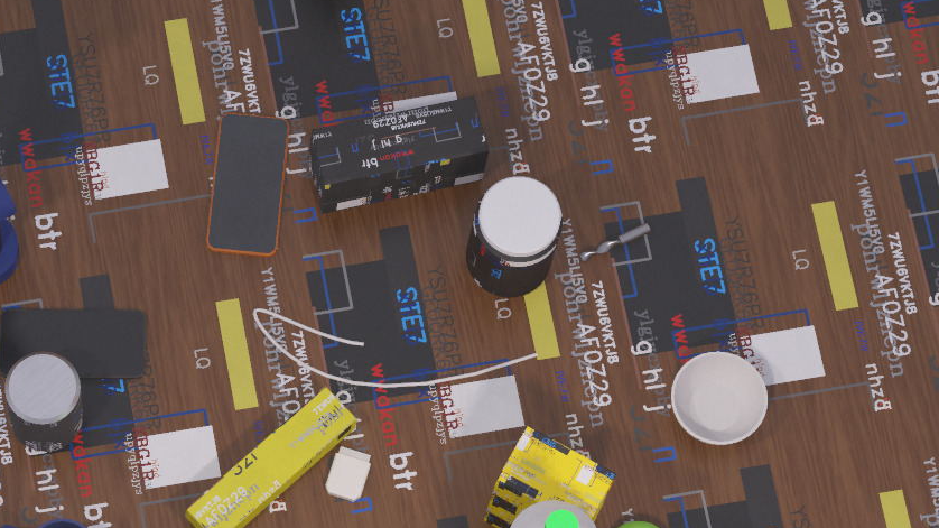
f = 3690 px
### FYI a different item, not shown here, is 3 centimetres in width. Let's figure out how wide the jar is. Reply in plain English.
Just about 8 centimetres.

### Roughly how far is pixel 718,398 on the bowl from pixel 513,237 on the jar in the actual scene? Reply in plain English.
28 centimetres

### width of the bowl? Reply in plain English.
It's about 9 centimetres across.

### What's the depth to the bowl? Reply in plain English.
The bowl sits about 372 centimetres away.

